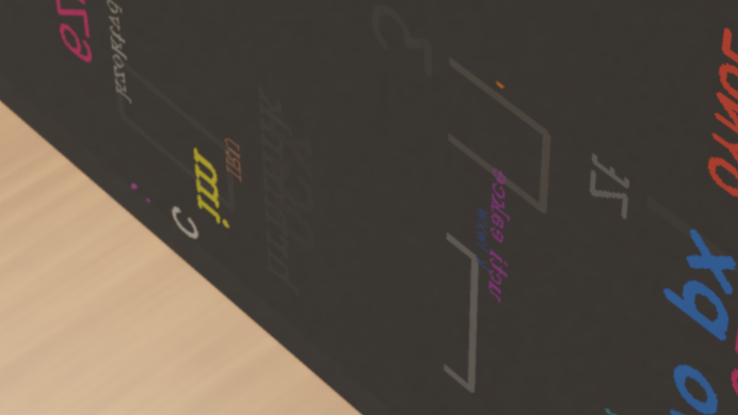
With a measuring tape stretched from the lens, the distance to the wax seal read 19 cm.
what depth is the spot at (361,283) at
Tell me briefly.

About 55 cm.

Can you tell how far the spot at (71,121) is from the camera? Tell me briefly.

It's 61.9 cm away.

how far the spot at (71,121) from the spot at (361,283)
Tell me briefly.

roughly 10.1 cm

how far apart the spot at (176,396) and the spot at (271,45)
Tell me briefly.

Approximately 26.8 cm.

